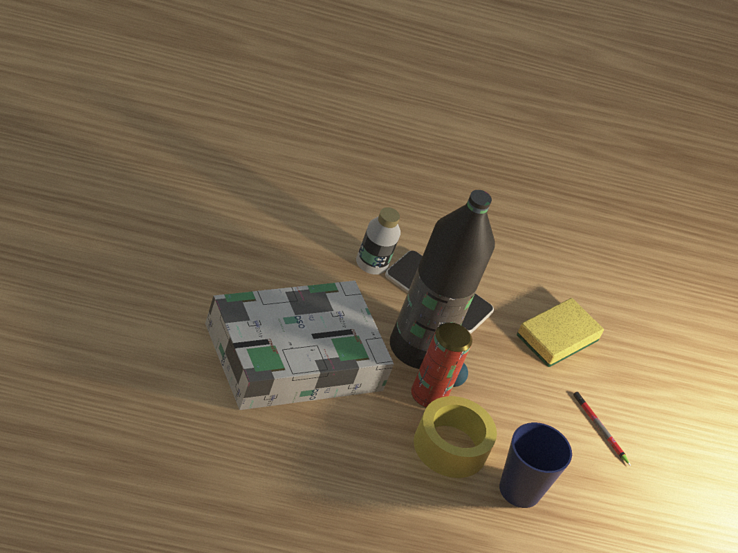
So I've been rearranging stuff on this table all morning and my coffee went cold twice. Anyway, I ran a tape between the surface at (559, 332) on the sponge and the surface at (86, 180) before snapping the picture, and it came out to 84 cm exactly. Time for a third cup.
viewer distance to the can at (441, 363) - 311 cm.
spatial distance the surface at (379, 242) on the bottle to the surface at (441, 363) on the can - 30 cm.
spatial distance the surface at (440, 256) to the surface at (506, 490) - 38 cm.
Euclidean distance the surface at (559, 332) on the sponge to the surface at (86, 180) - 84 cm.
